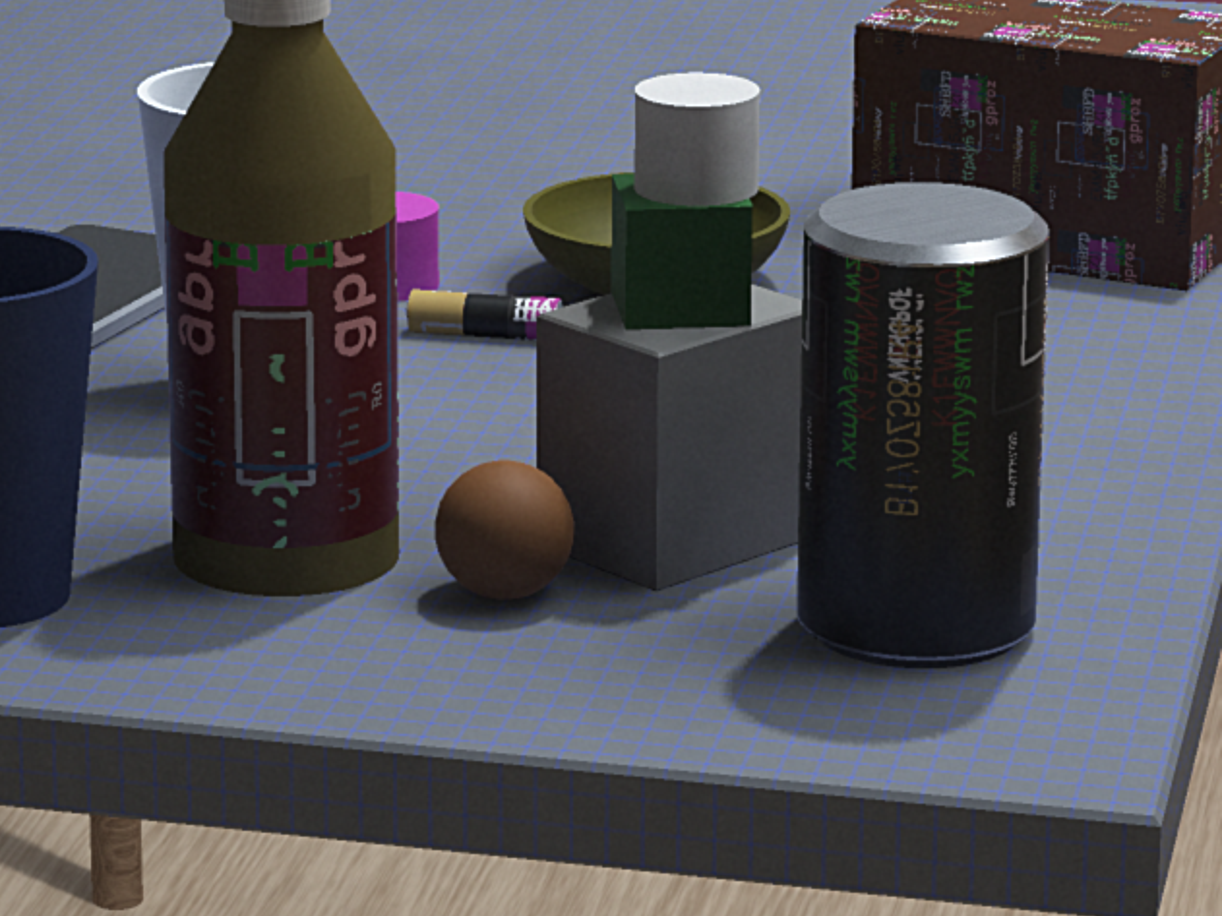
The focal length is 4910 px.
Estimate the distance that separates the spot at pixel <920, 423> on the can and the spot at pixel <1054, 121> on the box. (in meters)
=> Approx. 0.37 meters.
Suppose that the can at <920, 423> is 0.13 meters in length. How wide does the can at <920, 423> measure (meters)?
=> Approx. 0.06 meters.
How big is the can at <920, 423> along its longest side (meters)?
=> 0.13 meters.
